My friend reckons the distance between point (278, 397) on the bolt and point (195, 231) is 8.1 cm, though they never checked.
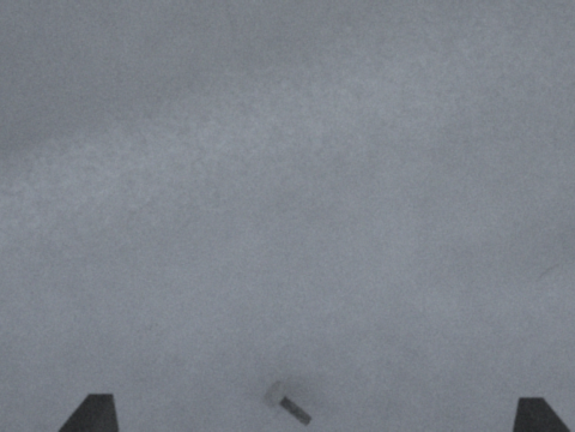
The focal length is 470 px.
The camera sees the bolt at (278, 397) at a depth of 16.5 cm.
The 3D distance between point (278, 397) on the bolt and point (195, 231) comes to 6.5 cm.
